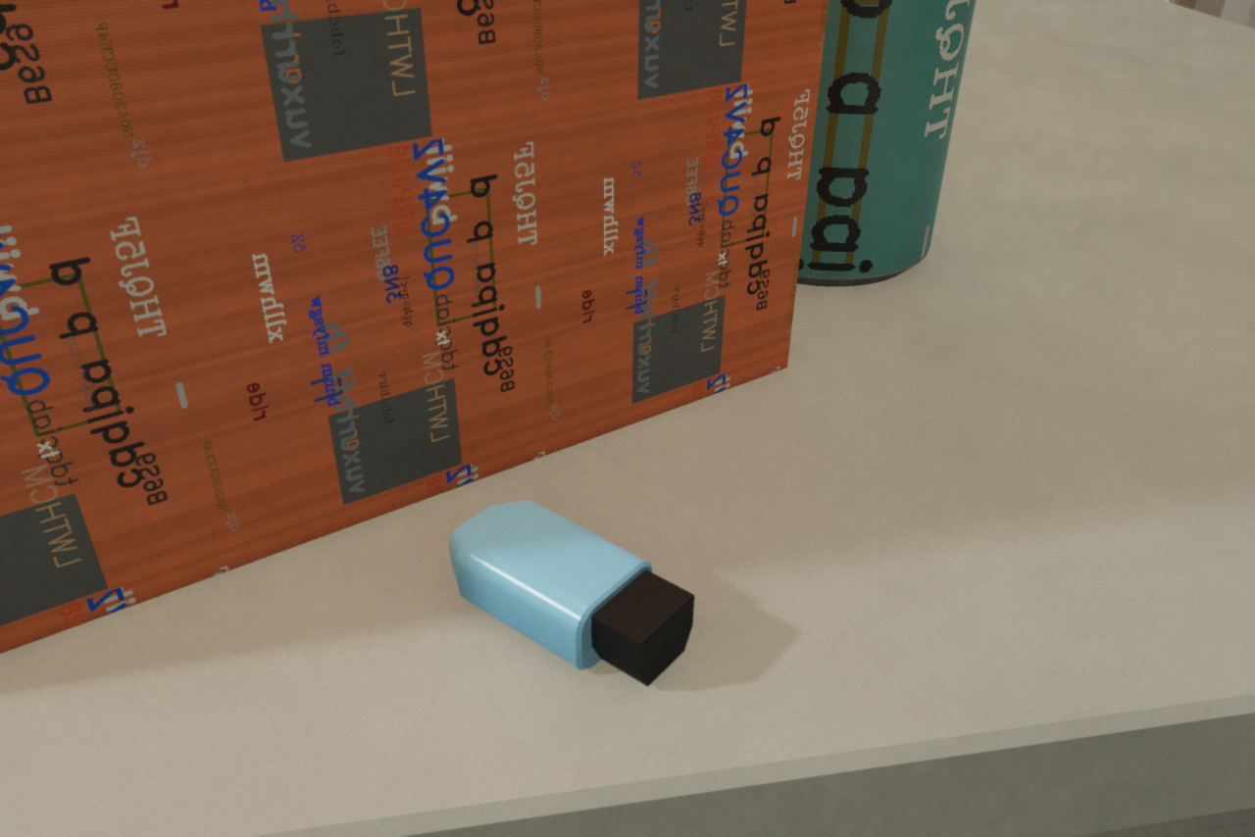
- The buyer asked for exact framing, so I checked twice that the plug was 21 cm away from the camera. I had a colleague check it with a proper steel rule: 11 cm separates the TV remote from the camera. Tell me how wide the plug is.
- about 2.7 cm
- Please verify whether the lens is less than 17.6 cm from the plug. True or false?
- false
